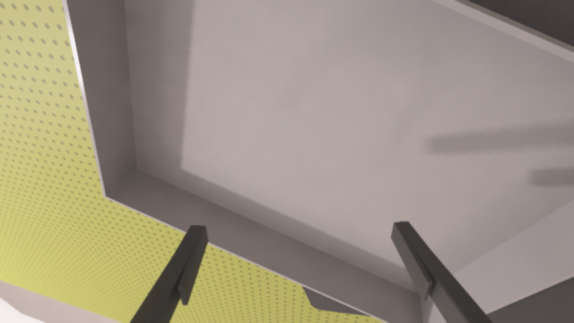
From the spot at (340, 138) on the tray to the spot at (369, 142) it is 0.017 m.
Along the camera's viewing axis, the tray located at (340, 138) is 0.165 m out.
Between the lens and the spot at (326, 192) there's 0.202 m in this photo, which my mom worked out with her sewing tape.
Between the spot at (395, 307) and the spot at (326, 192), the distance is 0.12 m.
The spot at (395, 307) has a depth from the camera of 0.229 m.
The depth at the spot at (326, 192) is 0.202 m.
